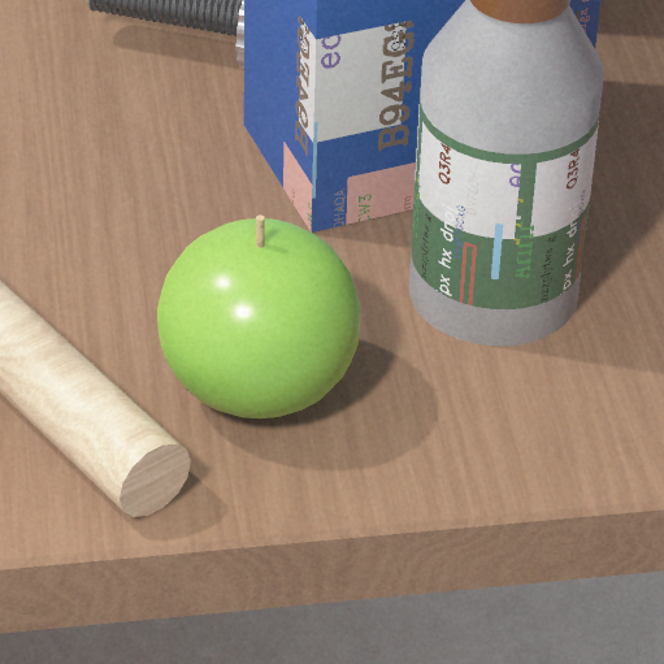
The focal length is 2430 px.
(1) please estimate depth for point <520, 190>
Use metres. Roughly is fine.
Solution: 0.72
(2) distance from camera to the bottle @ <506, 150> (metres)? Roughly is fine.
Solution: 0.71
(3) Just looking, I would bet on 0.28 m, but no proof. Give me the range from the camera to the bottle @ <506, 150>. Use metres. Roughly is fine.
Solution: 0.71
